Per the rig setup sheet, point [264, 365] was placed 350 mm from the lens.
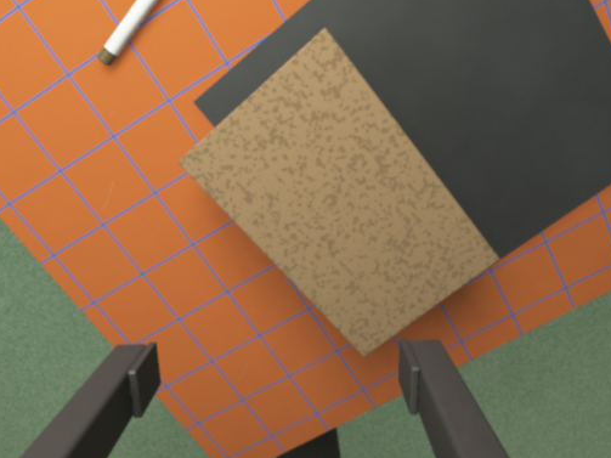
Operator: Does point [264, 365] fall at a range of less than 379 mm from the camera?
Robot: yes
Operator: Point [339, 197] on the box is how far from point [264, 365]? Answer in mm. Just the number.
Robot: 181
